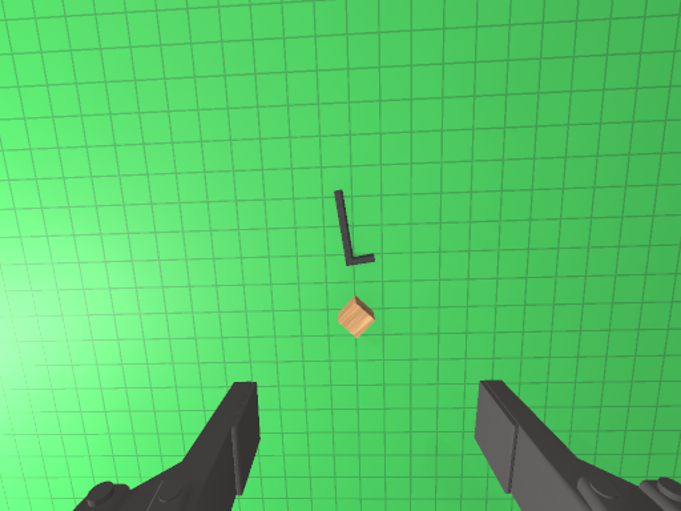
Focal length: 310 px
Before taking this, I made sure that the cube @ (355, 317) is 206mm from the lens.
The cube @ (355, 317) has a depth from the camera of 206mm.
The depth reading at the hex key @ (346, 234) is 210mm.
